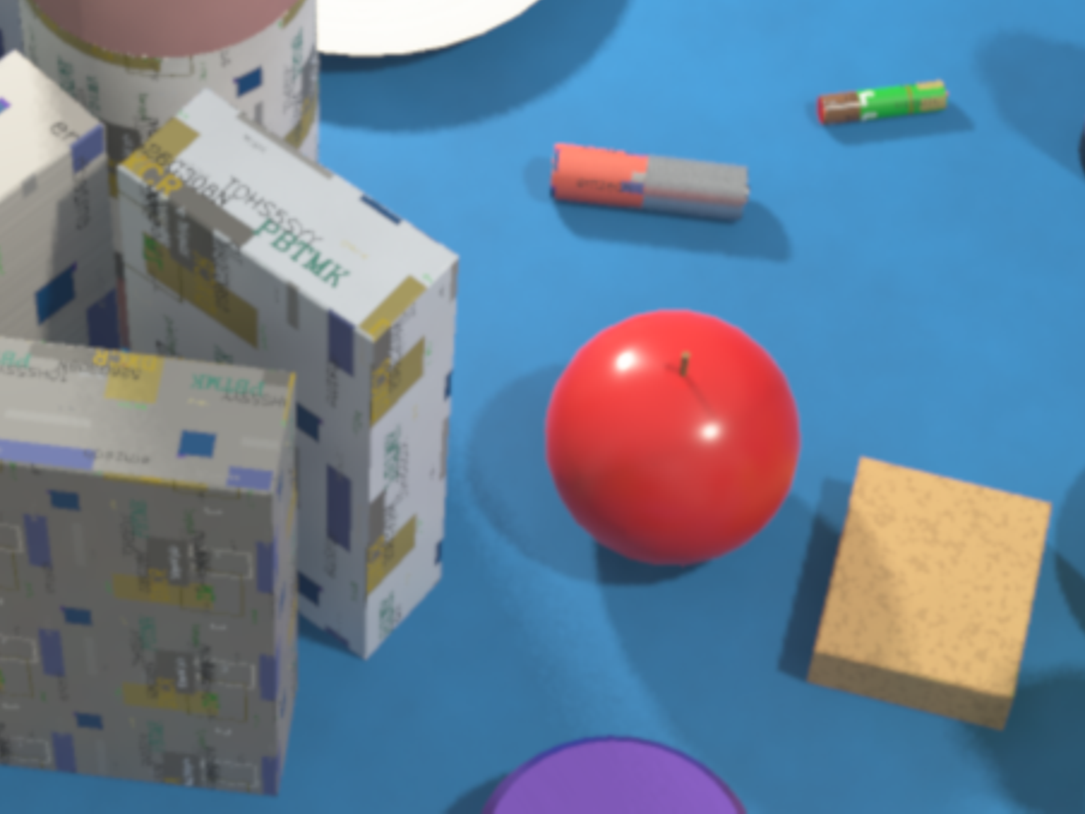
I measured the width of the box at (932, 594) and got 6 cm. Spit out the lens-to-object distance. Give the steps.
Real size = 6.0 cm, as given
Edge pixels: (833, 569), (1027, 616)
Size in pixels = sqrt((1027 - 833)^2 + (616 - 569)^2) = 200 px
Focal length ≈ 3480 px
Depth = focal length * real size / size in pixels = 3480 * 6.0 / 200 = 104.4 cm
